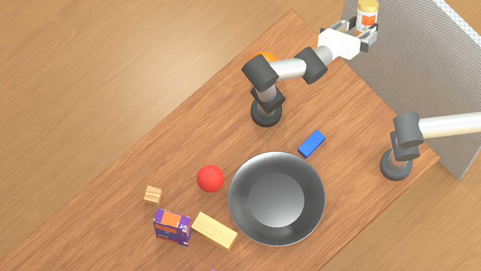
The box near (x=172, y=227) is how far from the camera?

327 cm.

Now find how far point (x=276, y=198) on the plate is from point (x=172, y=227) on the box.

32 cm.

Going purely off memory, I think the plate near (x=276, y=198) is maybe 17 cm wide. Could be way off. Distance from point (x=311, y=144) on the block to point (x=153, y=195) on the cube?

41 cm.

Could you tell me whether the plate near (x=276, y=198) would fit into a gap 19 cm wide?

No.

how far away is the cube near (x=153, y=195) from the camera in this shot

343 cm.

